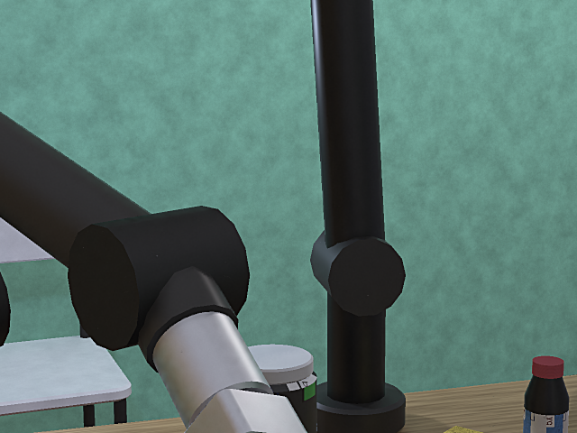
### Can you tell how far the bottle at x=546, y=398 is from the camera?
1164 mm

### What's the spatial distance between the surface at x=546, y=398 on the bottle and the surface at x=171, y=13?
2405 mm

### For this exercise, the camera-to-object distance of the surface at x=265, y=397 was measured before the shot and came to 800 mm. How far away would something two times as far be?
1600 mm

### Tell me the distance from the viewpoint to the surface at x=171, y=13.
3255 mm

